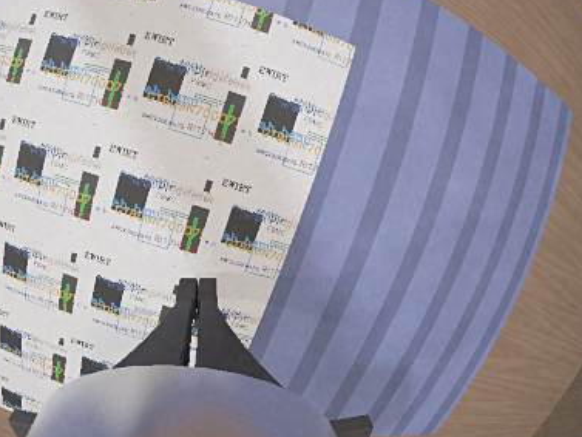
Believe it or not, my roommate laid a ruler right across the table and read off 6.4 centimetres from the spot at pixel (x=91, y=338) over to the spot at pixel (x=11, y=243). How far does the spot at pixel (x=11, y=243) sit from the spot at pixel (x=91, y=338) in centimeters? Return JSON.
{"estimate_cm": 6.4}
